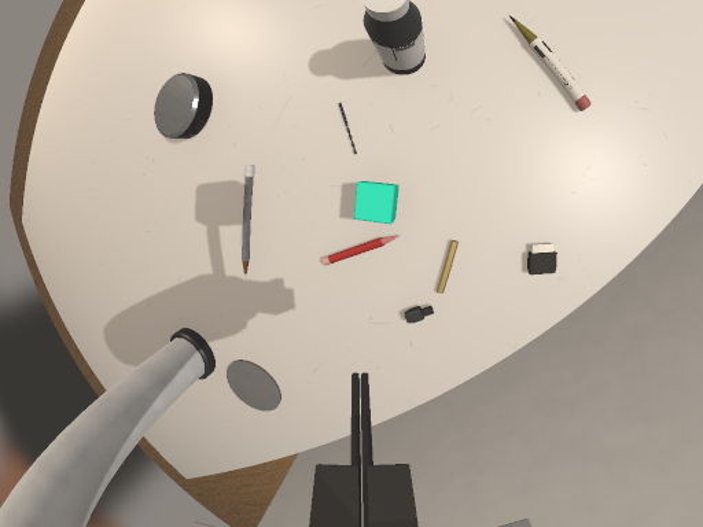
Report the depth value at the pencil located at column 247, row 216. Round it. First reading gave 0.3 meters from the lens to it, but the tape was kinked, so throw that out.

0.33 meters

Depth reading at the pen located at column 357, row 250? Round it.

0.3 meters

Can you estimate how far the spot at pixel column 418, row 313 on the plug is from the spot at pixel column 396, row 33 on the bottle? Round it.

0.26 meters

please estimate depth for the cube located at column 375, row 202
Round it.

0.26 meters

